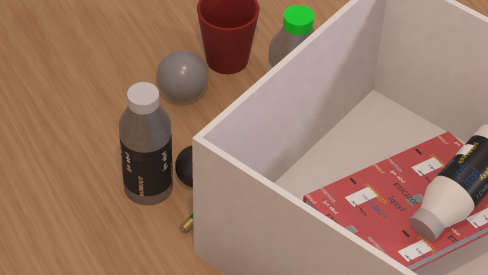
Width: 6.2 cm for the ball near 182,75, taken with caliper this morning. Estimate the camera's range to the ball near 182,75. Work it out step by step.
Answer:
Real span = 6.2 cm, as given
Edges: (156, 76), (208, 76)
Apparent span = 208 - 156 = 52 px
Focal length ≈ 1220 px
Distance = focal length × real span / apparent span = 1220 × 6.2 / 52 = 145.5 cm
